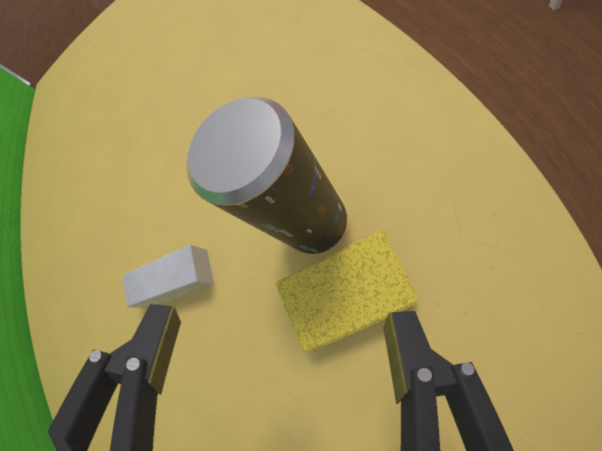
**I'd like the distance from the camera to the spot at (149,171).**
0.326 m from the camera.

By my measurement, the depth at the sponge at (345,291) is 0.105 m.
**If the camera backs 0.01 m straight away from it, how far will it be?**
That comes to 0.115 m.

